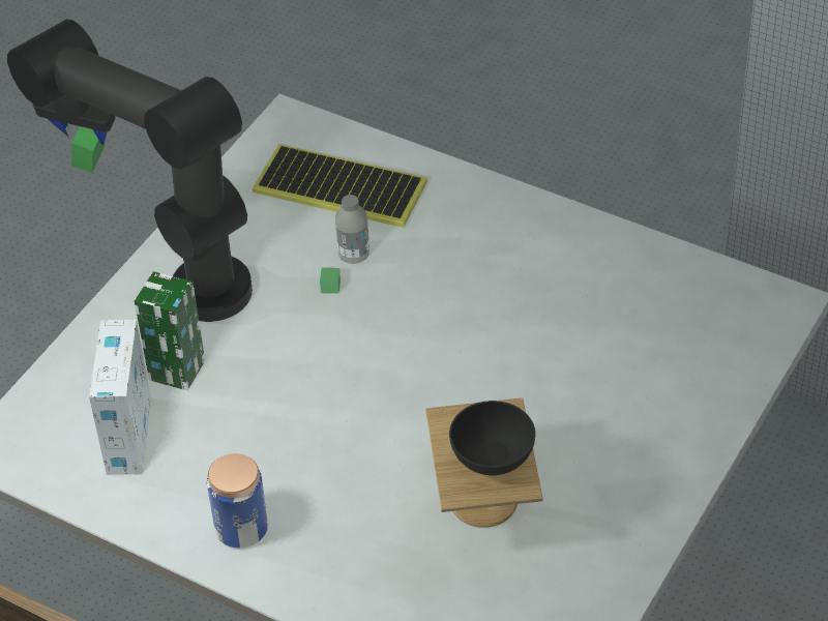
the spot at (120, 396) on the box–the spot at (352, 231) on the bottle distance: 60 cm.
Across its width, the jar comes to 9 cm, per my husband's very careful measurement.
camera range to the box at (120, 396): 346 cm.
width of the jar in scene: 9 cm.
